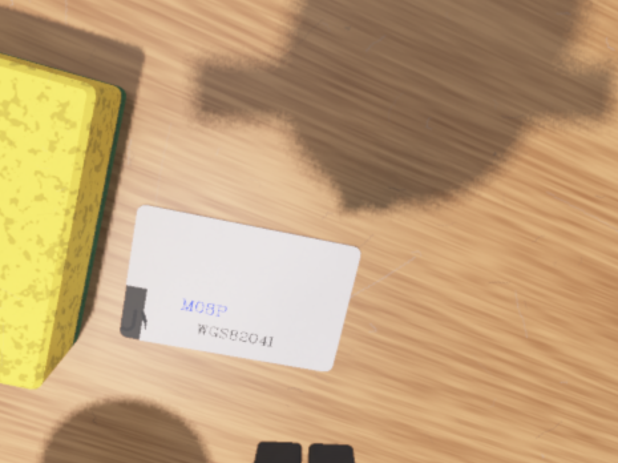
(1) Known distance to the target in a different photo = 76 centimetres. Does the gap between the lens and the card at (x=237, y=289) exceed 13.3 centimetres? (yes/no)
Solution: yes
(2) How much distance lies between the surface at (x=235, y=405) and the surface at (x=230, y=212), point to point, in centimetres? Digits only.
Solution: 8.1
